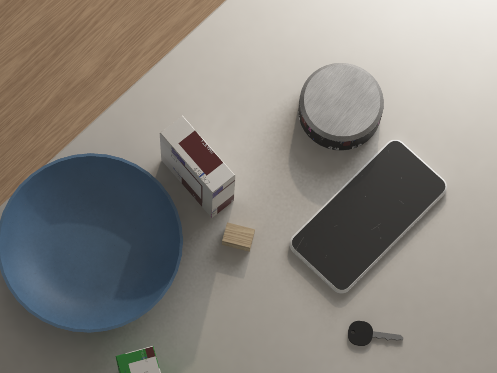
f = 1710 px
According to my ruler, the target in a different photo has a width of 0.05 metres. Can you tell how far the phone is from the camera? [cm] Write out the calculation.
True size ≈ 7.7 cm
Endpoints: (341, 188), (395, 243)
Size in pixels = √((395 − 341)² + (243 − 188)²) = 77 px
Distance = focal length × true size ÷ size in pixels = 1710 × 7.7 ÷ 77 = 171.0 cm
